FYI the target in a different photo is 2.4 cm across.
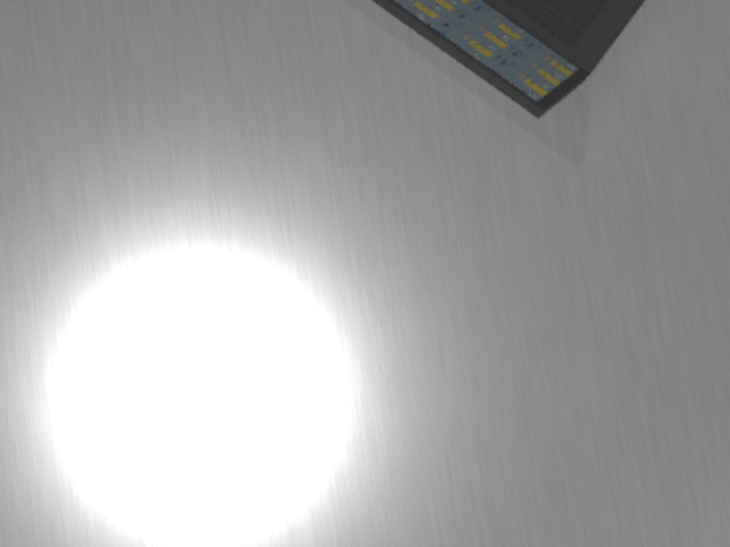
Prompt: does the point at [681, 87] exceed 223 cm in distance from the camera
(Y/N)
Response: N

